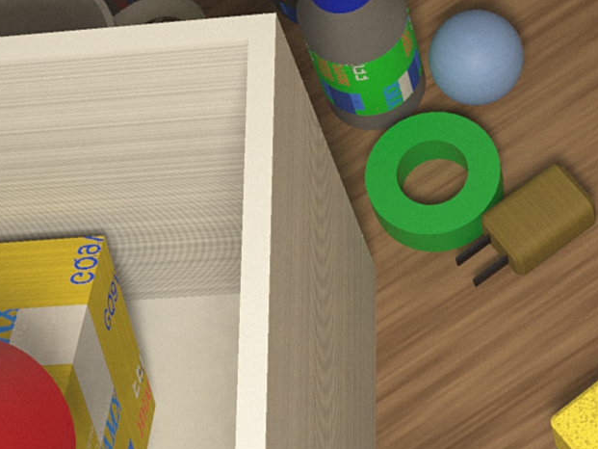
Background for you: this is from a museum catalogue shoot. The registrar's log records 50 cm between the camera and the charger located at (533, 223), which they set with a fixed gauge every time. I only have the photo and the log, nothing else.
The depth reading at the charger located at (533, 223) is 50 cm.
